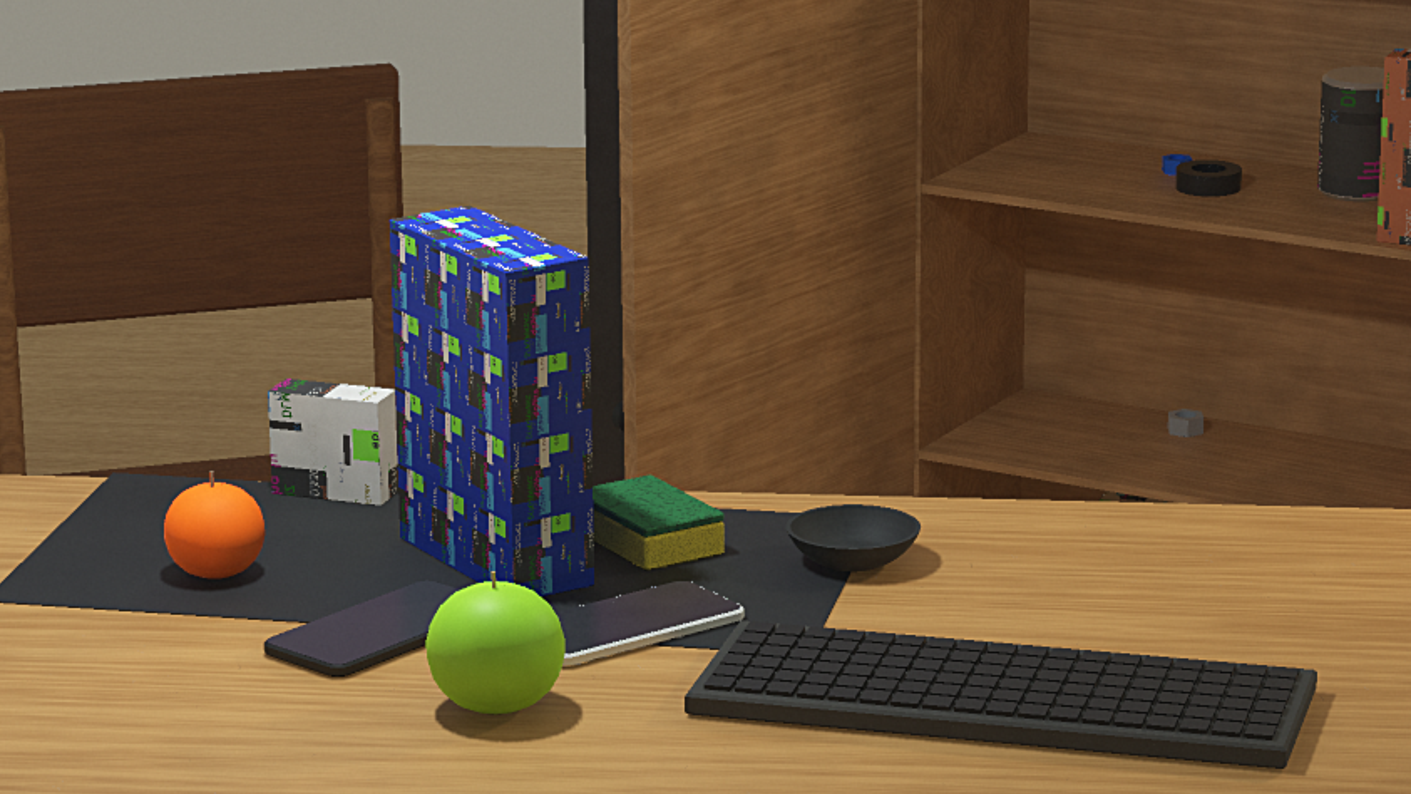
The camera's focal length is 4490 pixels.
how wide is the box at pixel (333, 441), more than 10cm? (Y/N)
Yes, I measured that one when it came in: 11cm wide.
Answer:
Y.
